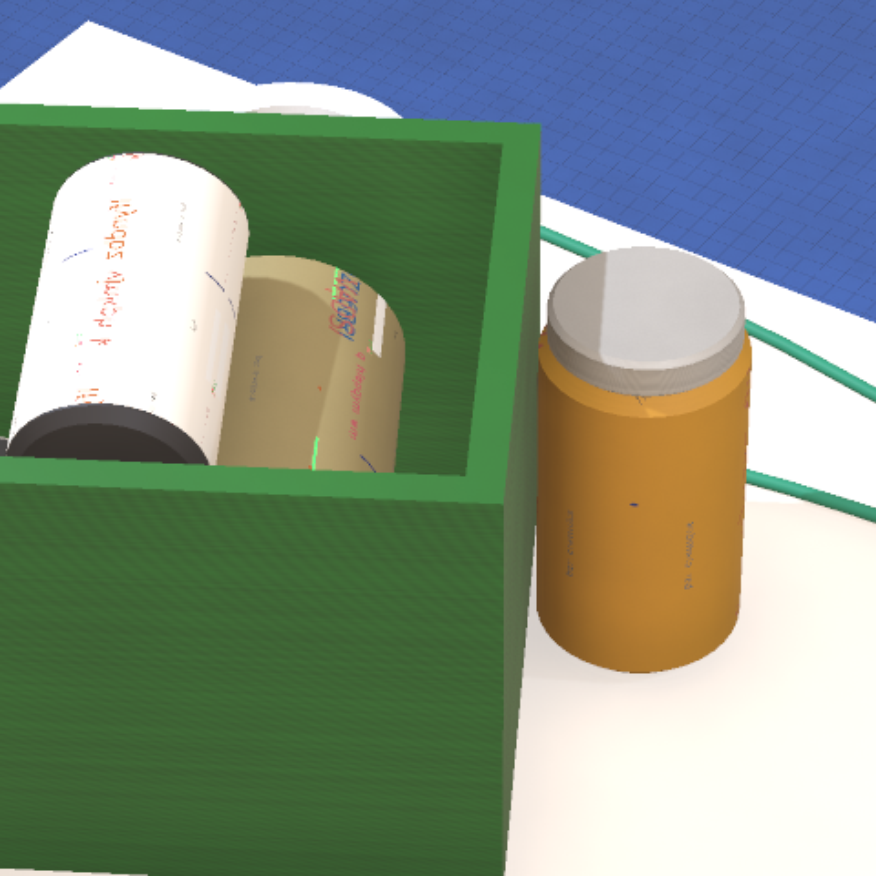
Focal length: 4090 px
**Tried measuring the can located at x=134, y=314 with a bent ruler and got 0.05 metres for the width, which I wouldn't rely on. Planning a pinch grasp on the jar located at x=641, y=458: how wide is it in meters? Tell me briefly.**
Somewhere near 0.07 metres.

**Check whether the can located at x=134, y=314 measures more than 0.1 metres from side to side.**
No

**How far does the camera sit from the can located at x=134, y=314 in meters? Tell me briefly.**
Roughly 1.3 metres.

